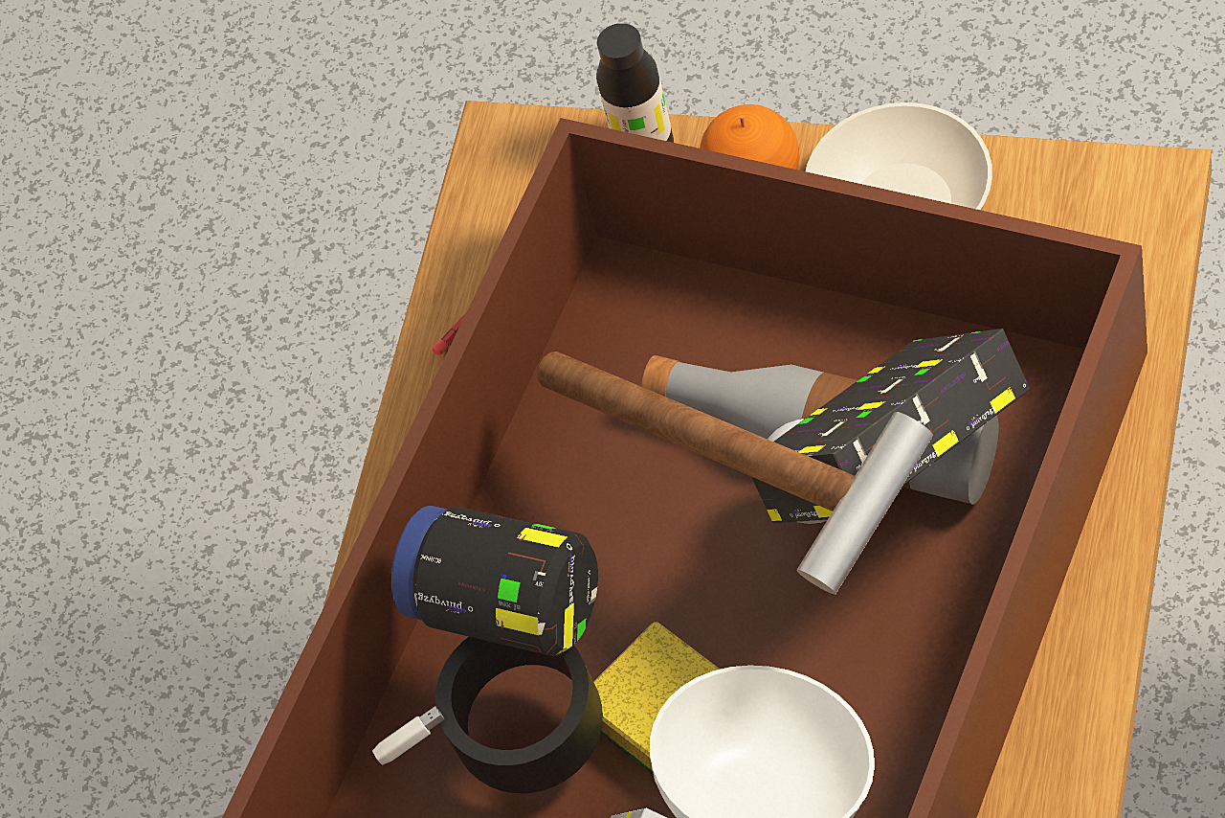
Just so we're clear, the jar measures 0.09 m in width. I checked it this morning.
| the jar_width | 0.09 m |
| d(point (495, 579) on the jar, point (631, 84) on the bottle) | 0.52 m |
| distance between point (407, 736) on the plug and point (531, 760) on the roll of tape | 0.09 m |
